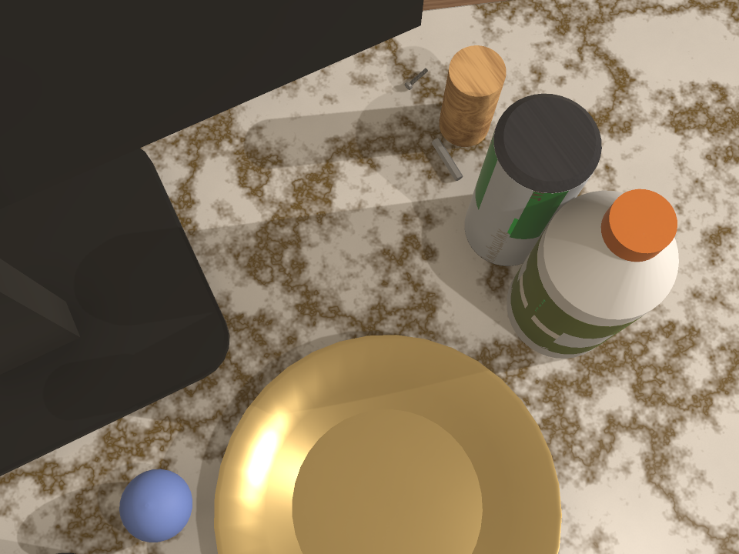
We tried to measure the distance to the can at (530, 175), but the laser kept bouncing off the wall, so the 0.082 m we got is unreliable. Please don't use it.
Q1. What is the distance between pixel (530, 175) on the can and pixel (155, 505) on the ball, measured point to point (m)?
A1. 0.263

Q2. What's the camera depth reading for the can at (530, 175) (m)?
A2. 0.383

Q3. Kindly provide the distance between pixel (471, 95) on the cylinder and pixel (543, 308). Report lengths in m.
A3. 0.134

